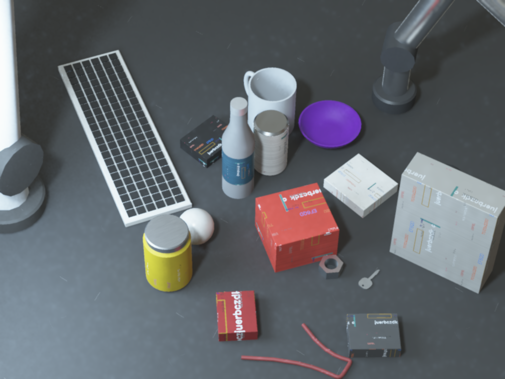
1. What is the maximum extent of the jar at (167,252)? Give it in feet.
The span of the jar at (167,252) along its longest direction is 0.5 feet.
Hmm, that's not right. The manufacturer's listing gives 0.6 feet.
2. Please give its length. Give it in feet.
The true length of the jar at (167,252), not its pixel size, is 0.6 feet.
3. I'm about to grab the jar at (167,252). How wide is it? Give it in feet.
The width of the jar at (167,252) is 0.3 feet.
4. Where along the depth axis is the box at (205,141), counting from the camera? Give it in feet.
Seen from the camera, the box at (205,141) lies at a depth of 10.8 feet.
